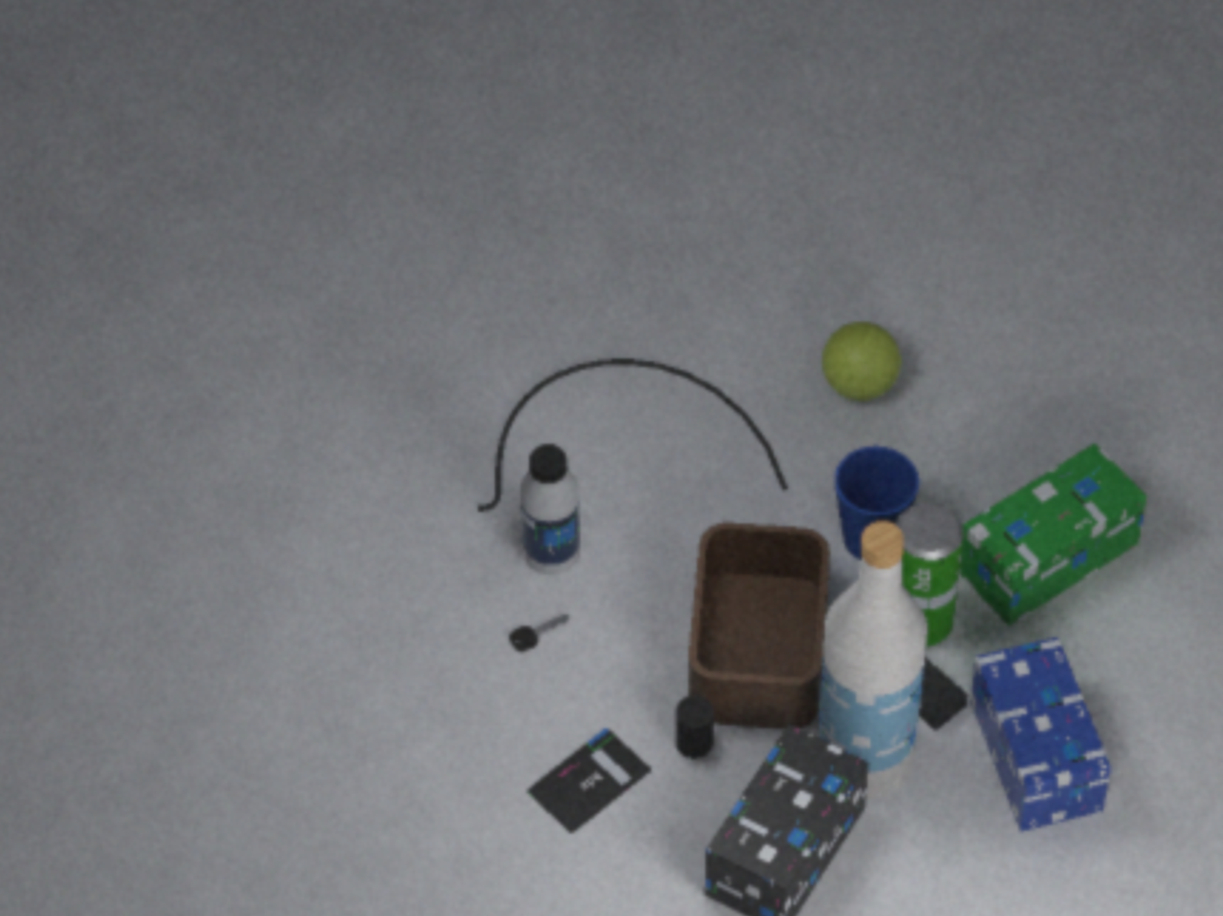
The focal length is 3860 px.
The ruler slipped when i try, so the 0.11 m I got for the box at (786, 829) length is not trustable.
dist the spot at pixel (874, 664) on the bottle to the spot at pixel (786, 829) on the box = 0.15 m
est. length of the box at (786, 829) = 0.14 m
